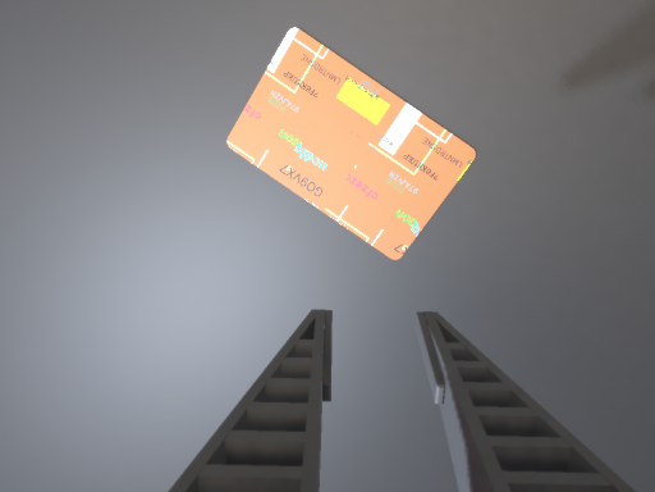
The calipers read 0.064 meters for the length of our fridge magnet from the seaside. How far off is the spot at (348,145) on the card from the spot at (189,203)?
About 0.073 meters
